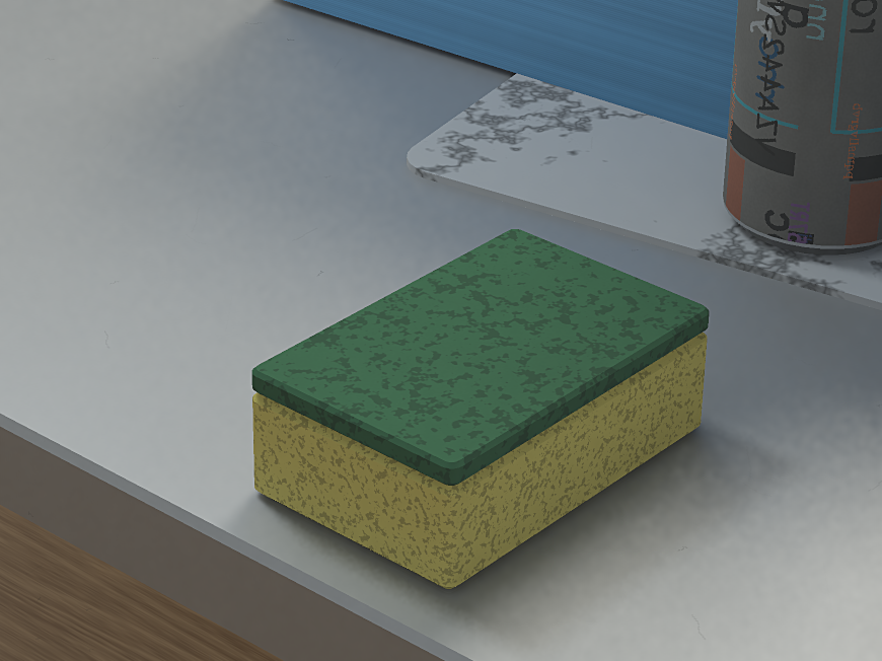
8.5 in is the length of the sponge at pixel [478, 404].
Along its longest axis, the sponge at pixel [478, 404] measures 8.5 in.
